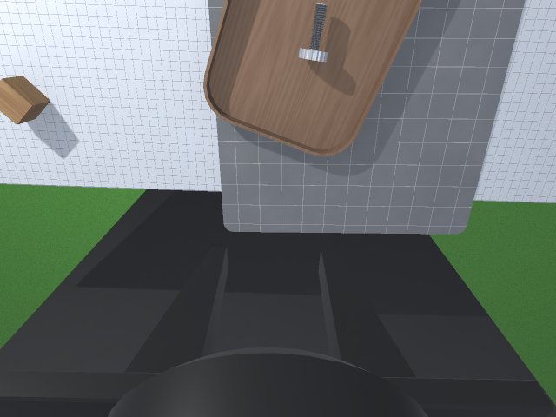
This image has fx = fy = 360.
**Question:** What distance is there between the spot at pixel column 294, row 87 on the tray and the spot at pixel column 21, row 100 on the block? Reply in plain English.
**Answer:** Looks like 28.7 cm.

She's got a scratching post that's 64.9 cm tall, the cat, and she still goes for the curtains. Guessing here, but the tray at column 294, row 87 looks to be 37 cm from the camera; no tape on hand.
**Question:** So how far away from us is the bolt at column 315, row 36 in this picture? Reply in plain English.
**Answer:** 35.1 cm from the camera.

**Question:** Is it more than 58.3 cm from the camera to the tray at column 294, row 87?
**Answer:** no

